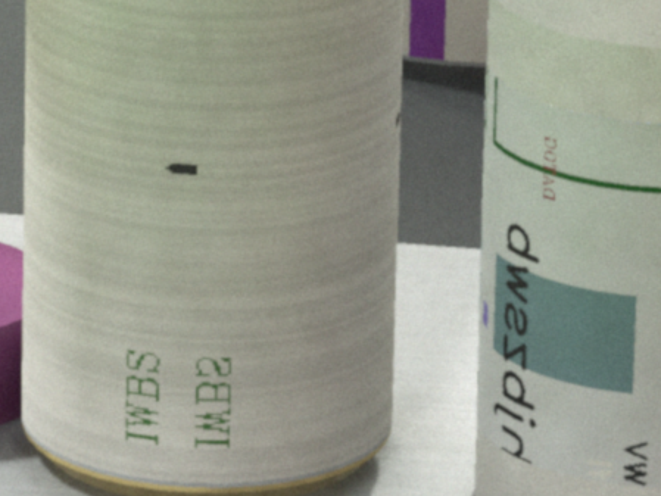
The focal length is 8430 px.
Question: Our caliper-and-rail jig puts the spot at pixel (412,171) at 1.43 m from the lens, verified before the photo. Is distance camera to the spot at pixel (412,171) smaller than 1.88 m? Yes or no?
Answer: Yes.

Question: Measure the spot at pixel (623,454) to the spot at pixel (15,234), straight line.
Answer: 0.16 m.

